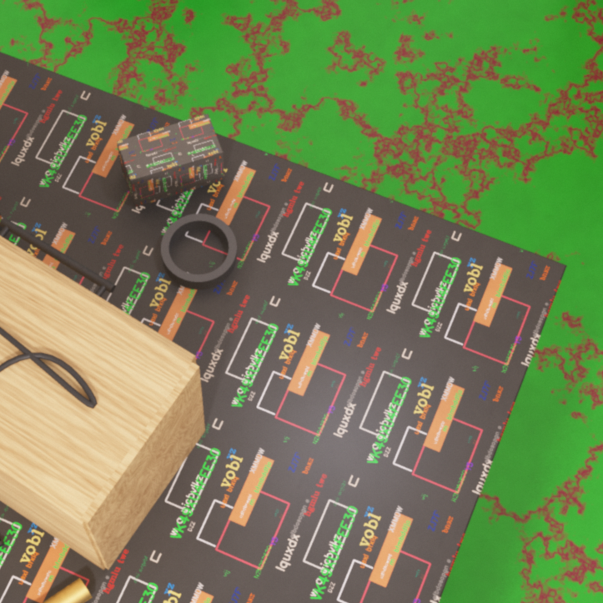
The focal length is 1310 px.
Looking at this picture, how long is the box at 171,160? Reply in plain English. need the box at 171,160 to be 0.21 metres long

That's around 0.13 metres.

